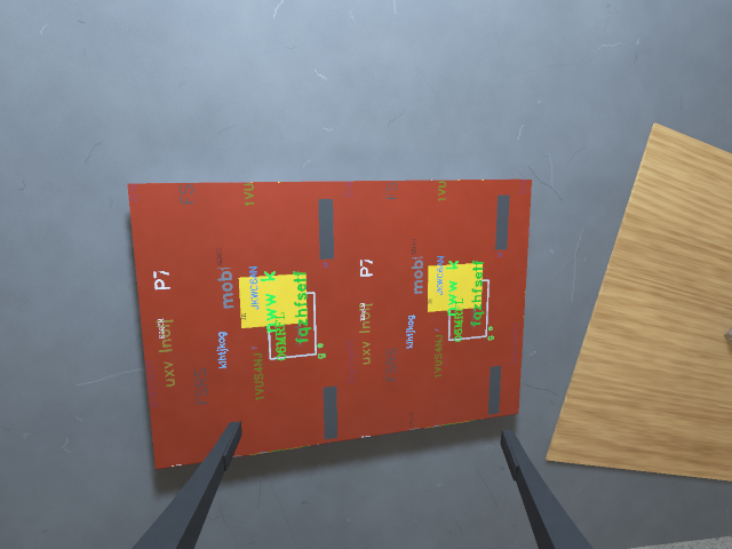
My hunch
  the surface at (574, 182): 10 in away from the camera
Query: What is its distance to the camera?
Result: Around 13.2 in.
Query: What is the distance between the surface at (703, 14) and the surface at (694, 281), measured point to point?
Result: Around 7.4 in.
